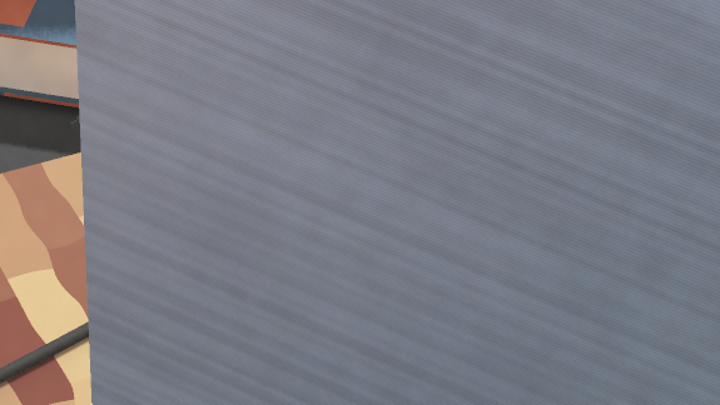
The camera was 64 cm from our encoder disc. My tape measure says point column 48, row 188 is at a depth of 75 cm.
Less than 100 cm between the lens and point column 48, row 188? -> Yes.
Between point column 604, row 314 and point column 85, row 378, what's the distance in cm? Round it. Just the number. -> 23
